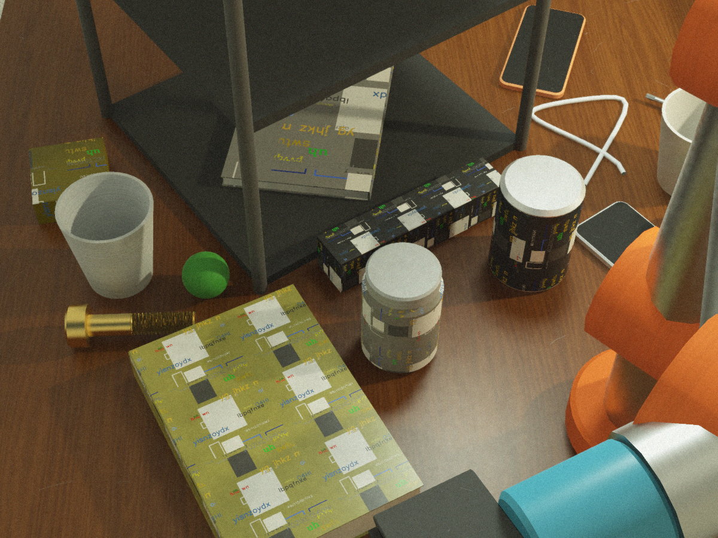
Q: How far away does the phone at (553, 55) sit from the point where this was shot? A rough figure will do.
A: 1.23 m
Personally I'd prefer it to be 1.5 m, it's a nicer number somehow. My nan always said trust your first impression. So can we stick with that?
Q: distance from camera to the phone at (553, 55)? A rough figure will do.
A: 1.23 m
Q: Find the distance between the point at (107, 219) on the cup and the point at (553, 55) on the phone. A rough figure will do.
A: 0.53 m
